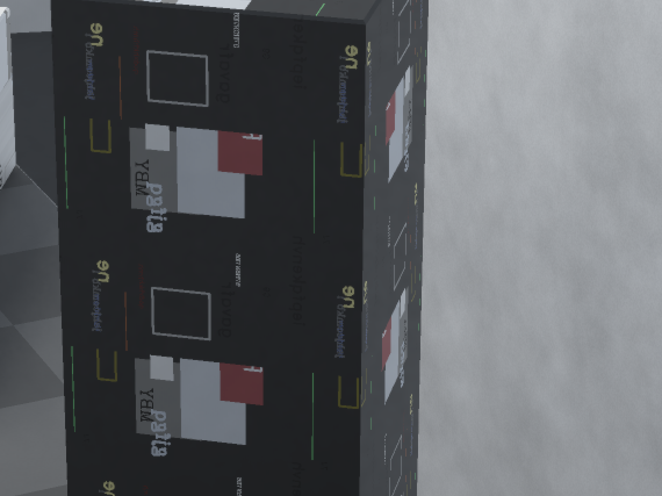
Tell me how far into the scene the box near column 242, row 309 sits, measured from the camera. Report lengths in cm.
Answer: The box near column 242, row 309 sits about 68.7 centimetres away.
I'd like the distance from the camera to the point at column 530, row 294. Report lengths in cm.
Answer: Close to 117.1 centimetres.
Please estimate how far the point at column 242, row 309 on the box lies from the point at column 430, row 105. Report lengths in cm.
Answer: Approximately 54.5 centimetres.
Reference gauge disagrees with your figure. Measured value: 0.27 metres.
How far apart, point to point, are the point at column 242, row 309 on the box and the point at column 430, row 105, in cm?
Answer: Straight line: 27 centimetres.
